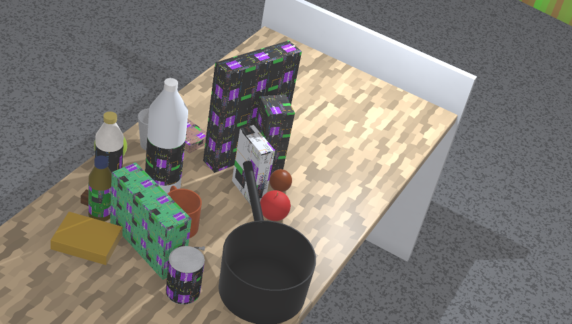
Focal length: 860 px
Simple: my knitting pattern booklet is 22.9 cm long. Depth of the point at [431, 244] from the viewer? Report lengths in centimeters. 299 cm
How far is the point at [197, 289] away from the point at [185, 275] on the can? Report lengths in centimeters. 7 cm
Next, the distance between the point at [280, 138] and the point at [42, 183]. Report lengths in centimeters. 118 cm
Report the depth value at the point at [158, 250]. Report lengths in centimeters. 183 cm
